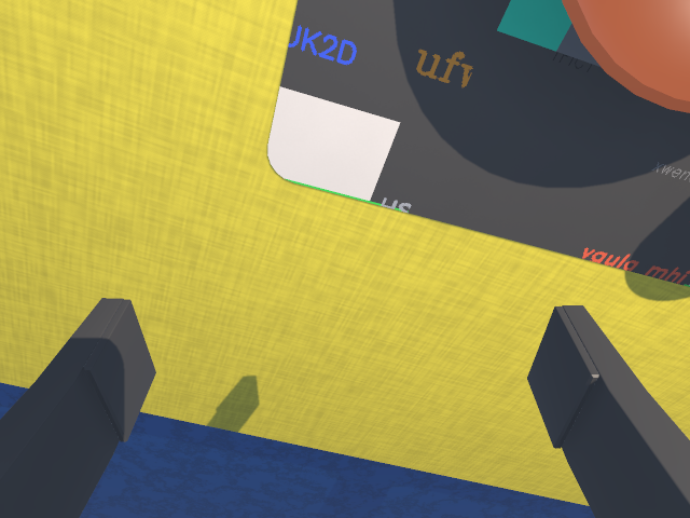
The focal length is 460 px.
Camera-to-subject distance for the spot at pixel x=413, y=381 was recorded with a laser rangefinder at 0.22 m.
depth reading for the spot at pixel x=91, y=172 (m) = 0.151
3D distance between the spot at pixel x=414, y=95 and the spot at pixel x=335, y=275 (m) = 0.074
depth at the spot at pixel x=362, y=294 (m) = 0.184
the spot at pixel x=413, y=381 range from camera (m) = 0.22
